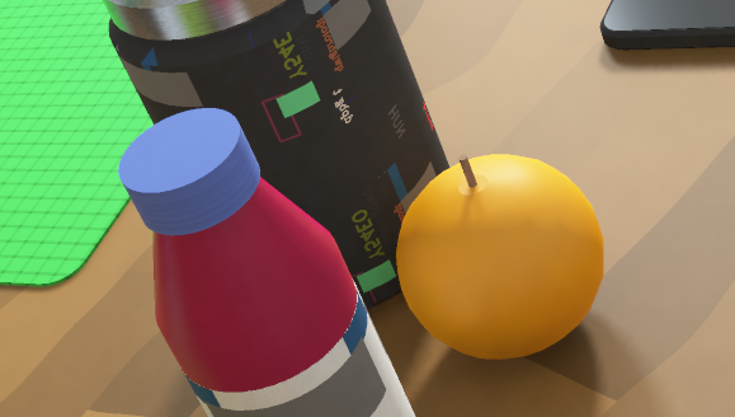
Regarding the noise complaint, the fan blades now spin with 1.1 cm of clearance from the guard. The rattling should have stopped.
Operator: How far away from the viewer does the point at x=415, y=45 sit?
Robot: approx. 65.8 cm
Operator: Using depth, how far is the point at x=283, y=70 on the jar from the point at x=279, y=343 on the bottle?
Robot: approx. 11.1 cm
